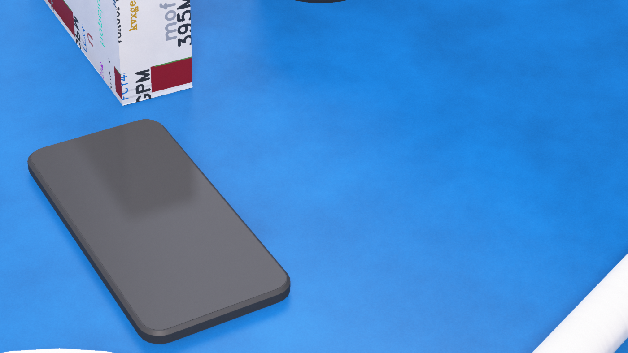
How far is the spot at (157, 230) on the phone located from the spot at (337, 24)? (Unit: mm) 228
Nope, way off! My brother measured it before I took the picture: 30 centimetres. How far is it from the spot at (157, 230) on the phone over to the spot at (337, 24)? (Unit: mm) 300
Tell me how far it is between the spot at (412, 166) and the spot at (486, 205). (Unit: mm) 62
